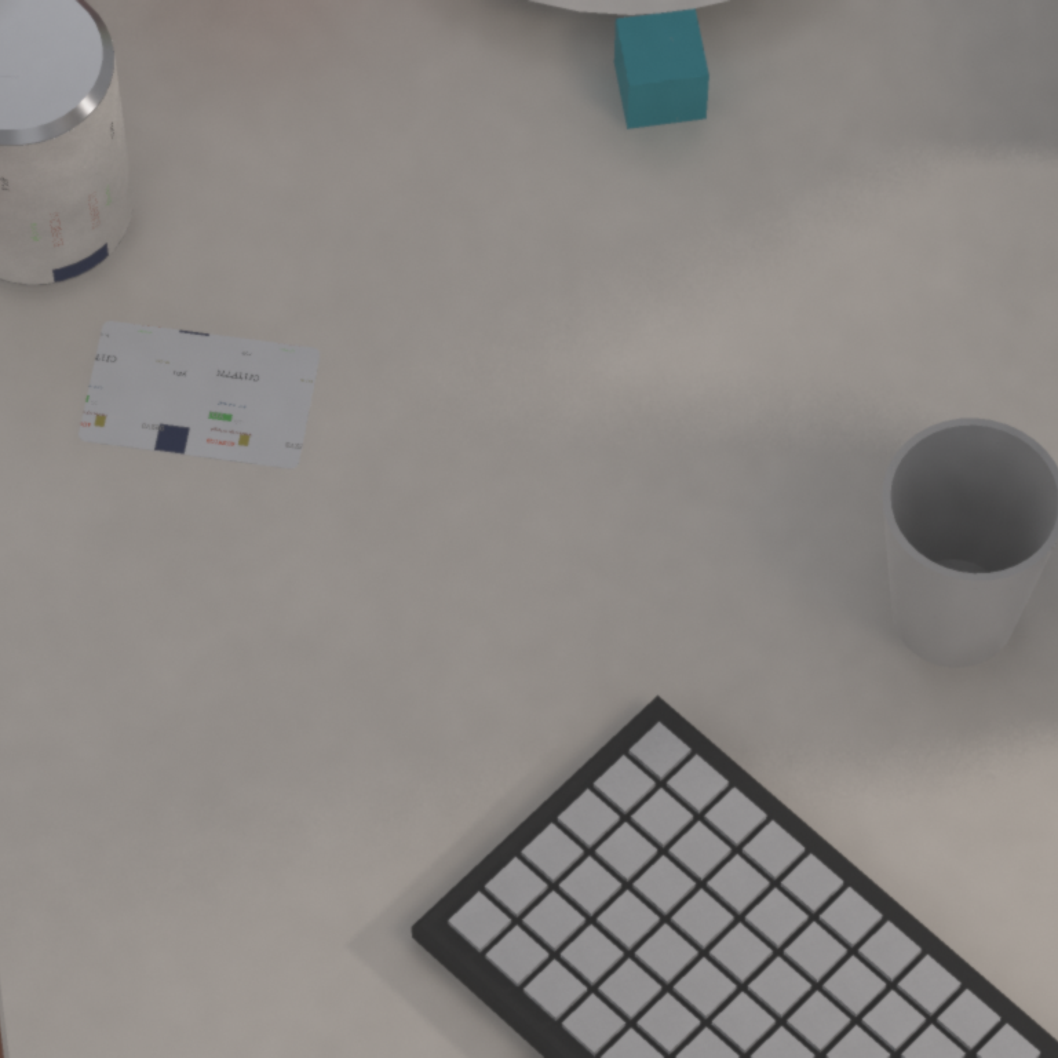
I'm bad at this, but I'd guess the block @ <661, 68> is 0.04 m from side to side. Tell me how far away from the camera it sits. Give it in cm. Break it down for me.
Real size ≈ 3.6 cm
Opposite edges: (615, 74), (706, 62)
Size in the image = √((706 - 615)² + (74 - 62)²) = 92 px
Focal length ≈ 4730 px
Depth = focal length × real size / size in the image = 4730 × 3.6 / 92 = 185.1 cm
